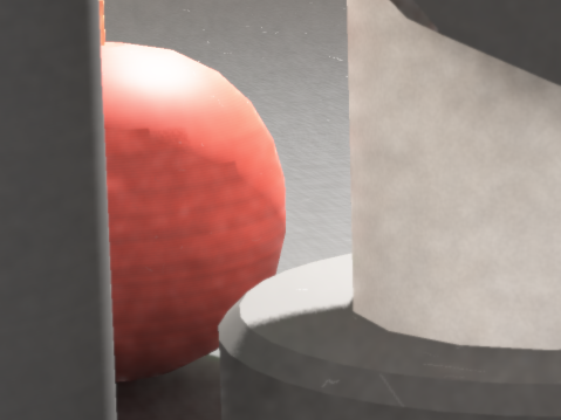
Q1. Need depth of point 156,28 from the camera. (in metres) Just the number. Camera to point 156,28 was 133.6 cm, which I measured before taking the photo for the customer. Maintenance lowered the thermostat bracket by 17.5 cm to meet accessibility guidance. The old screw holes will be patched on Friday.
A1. 1.336

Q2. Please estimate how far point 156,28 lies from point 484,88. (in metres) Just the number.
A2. 1.001

